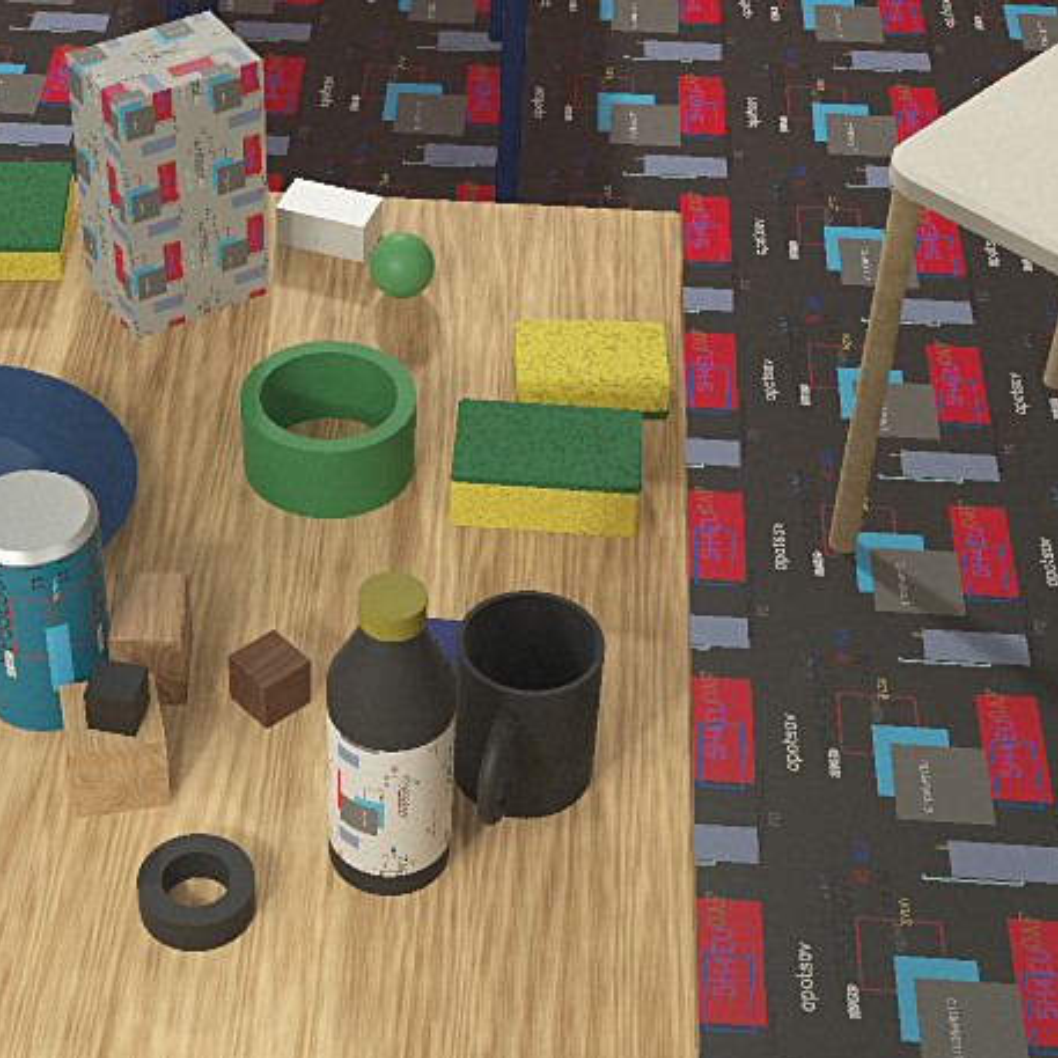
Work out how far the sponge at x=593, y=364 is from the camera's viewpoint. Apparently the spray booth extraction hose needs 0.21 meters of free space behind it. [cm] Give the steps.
Physical size ≈ 8.9 cm
Endpoints: (513, 367), (671, 372)
Size in pixels = √((671 − 513)² + (372 − 367)²) = 158 px
Focal length ≈ 2380 px
Depth = focal length × physical size / size in pixels = 2380 × 8.9 / 158 = 134.1 cm
